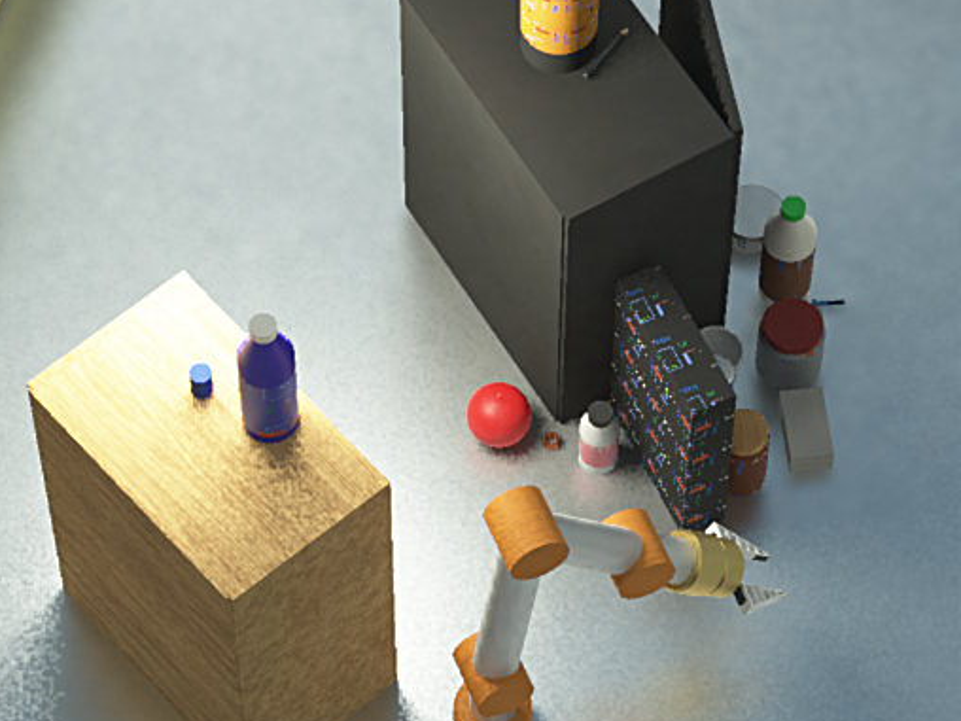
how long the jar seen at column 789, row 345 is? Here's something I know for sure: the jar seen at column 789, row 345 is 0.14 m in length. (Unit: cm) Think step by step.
Actual size ≈ 14.0 cm (your figure)
There's nothing to calculate: the length is 14.0 cm.
